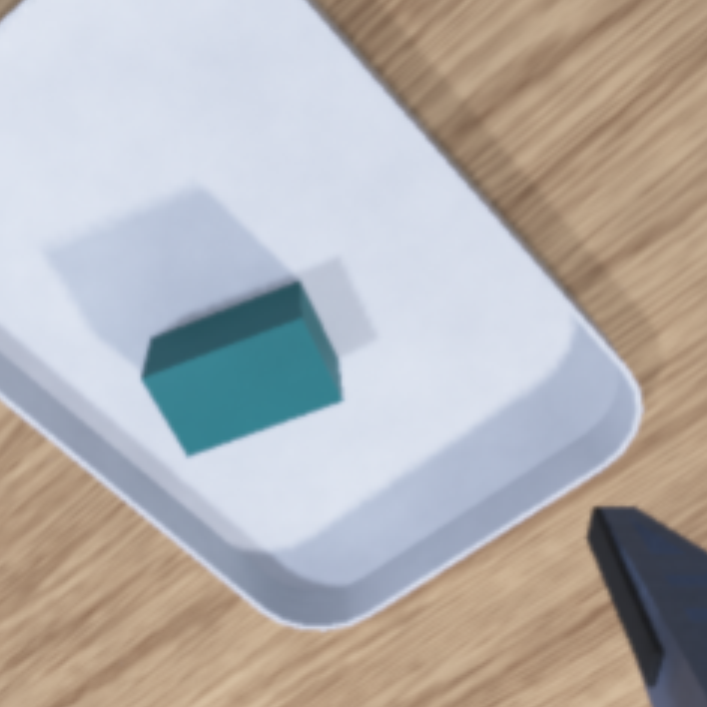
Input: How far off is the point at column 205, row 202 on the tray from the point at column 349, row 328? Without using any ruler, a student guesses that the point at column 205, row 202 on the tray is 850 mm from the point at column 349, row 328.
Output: 85 mm
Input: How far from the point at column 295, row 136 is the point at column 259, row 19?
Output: 48 mm
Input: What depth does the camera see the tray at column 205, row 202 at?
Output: 342 mm
